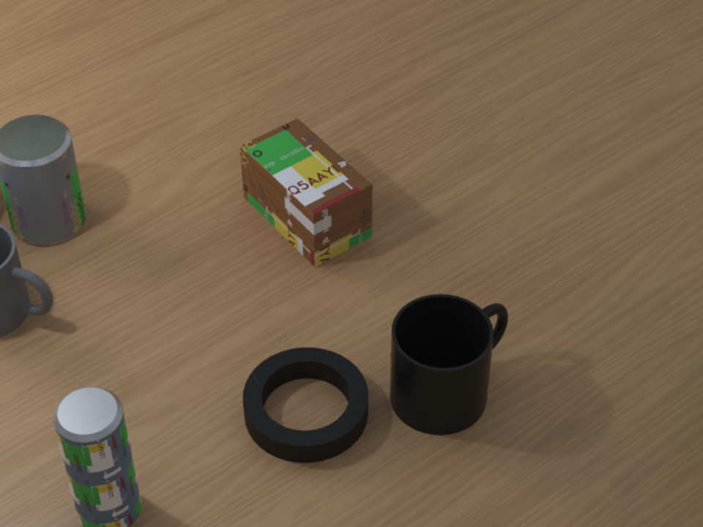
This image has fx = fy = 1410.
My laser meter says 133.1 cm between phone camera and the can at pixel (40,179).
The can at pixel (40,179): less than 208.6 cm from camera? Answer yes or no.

Yes

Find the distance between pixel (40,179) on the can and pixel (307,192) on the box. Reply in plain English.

The straight-line distance between pixel (40,179) on the can and pixel (307,192) on the box is 25.1 cm.

